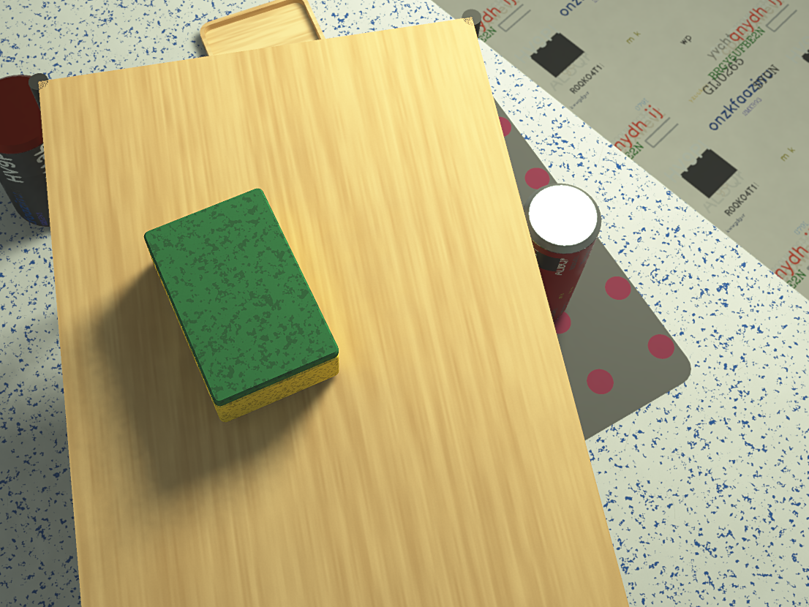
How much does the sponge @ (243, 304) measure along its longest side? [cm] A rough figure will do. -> 10 centimeters
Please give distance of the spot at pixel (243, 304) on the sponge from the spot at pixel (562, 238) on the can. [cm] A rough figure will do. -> 29 centimeters
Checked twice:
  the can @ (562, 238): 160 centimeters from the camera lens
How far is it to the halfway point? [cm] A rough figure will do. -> 80 centimeters
